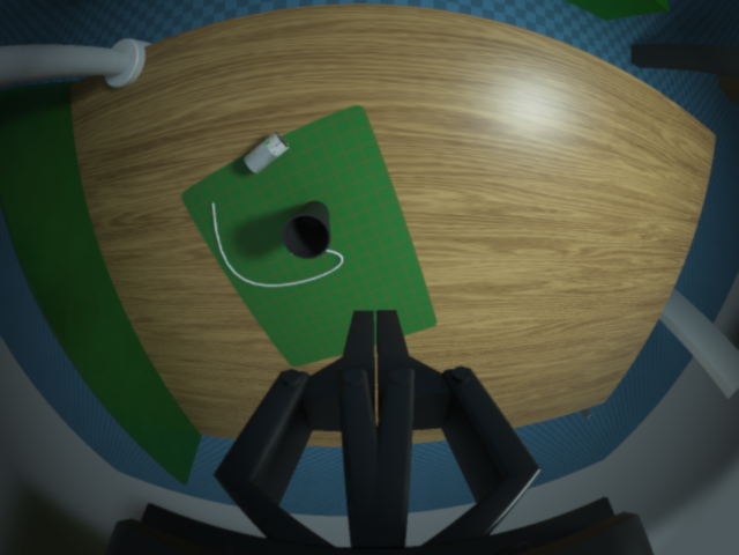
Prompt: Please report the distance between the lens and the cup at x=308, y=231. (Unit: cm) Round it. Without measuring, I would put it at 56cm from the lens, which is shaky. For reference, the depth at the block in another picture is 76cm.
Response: 45cm.

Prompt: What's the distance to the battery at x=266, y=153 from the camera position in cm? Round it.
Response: 37cm.

